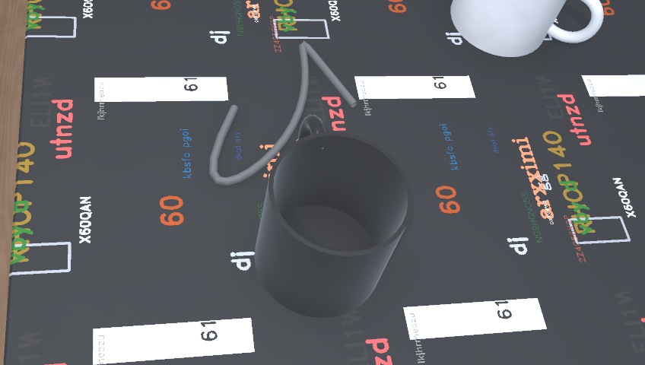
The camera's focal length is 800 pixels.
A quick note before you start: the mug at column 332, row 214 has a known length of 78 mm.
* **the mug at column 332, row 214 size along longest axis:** 78 mm
